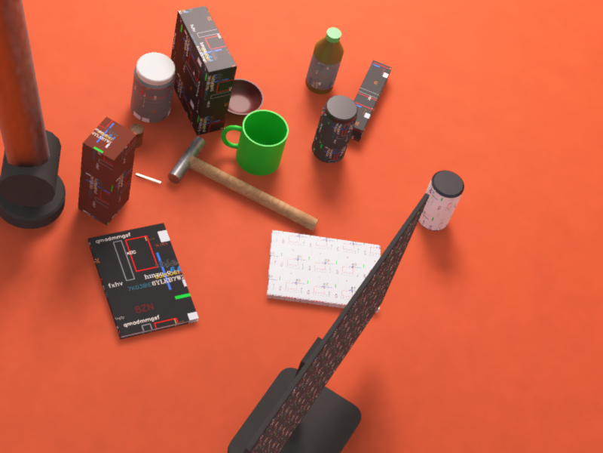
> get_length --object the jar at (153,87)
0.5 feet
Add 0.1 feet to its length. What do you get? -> Going by the figure you gave, it's 0.6 feet.
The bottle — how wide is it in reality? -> 0.2 feet
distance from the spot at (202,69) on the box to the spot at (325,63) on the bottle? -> 1 foot
